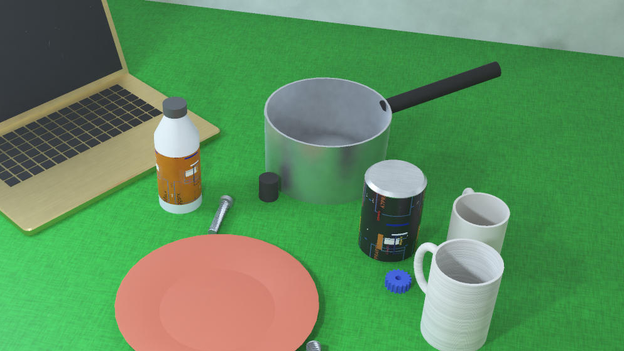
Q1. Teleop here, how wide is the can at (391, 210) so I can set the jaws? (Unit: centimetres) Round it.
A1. Around 7 centimeters, I'd say.

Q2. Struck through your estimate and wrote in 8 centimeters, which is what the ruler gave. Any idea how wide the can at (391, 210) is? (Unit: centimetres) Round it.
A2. 8 centimeters wide.

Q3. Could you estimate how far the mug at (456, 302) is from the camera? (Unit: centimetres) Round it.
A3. That's 107 centimeters.

